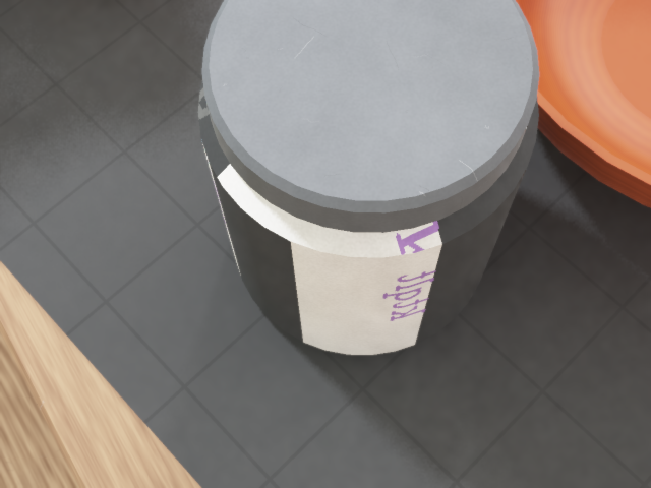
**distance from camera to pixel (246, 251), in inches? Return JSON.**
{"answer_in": 10}

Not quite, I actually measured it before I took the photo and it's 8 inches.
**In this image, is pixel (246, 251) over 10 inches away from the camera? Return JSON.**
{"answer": false}

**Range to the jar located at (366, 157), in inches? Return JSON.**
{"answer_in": 6}

